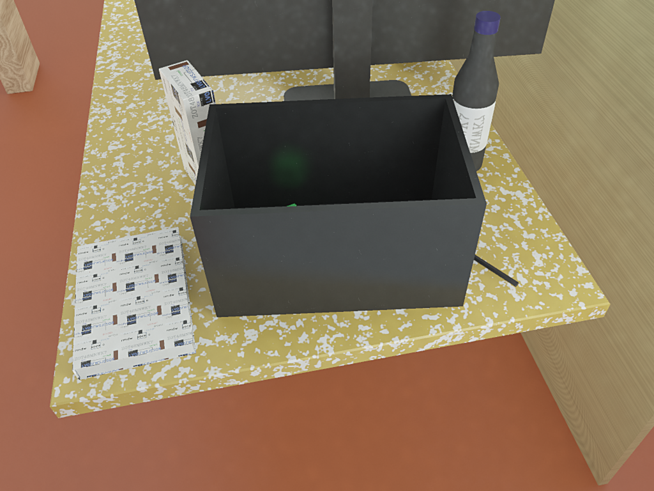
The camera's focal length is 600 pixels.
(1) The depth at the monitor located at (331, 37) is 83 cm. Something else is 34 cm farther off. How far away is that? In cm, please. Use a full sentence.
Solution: Going by the figure you gave, it's 117 cm.
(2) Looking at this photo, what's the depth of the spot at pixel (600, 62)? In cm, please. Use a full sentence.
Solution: The camera is separated from the spot at pixel (600, 62) by 90.3 cm.
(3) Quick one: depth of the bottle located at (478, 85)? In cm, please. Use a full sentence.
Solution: Measured from the camera, the bottle located at (478, 85) is 72.9 cm away.
